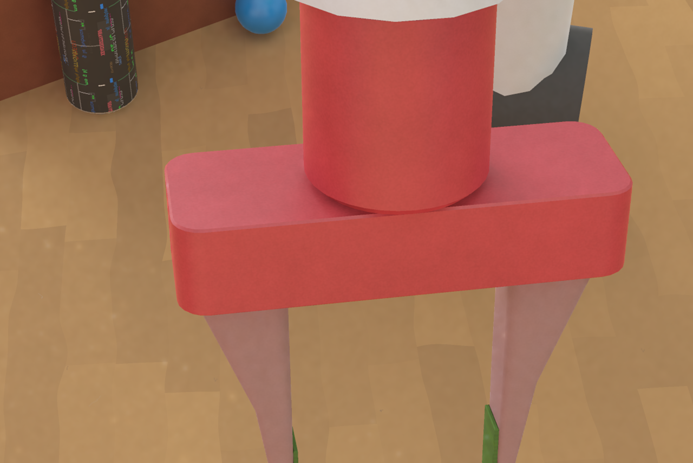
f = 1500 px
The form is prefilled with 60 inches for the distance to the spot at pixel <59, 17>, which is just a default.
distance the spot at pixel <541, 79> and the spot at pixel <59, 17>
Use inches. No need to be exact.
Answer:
About 13 inches.
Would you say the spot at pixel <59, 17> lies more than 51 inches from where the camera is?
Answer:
No.
